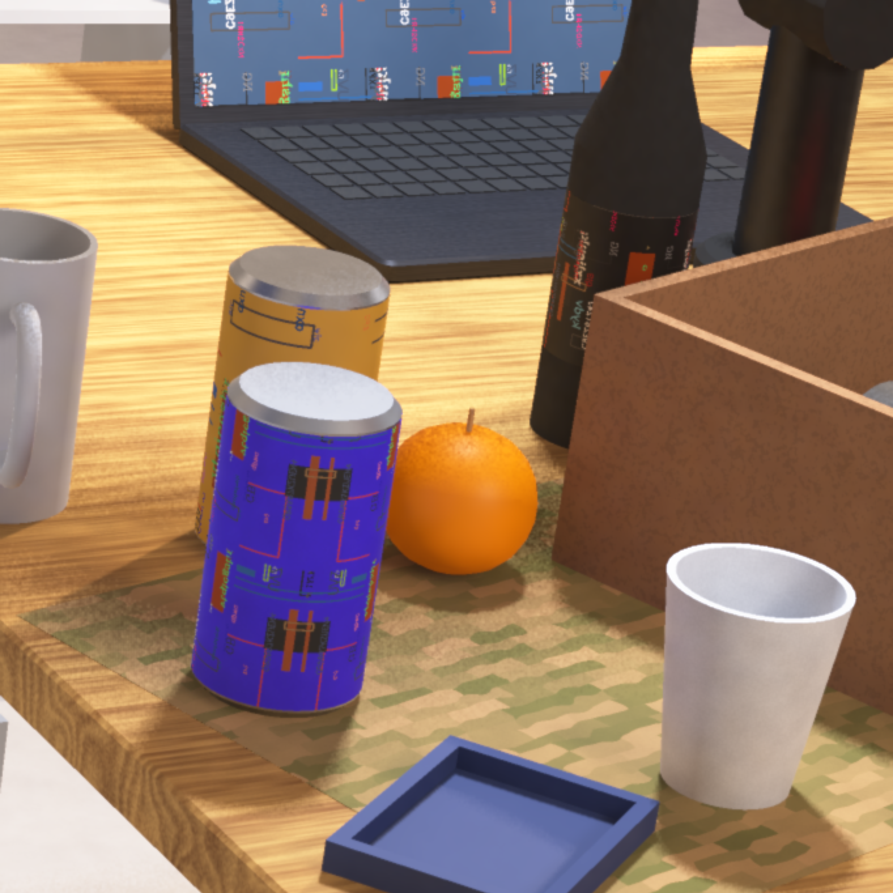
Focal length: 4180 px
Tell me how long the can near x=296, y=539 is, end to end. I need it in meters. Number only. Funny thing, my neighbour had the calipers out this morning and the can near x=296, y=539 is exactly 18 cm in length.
0.18

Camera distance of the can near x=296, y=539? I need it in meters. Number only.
2.09

